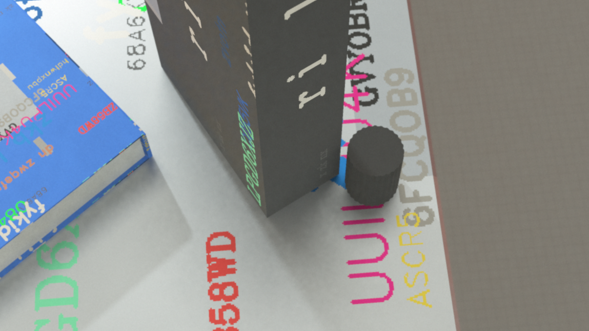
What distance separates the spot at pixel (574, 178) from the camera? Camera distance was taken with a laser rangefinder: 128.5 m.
It looks closer to 128.5cm, so I'd double-check that 128.5 m.

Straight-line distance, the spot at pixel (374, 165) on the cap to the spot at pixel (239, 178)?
6.3cm

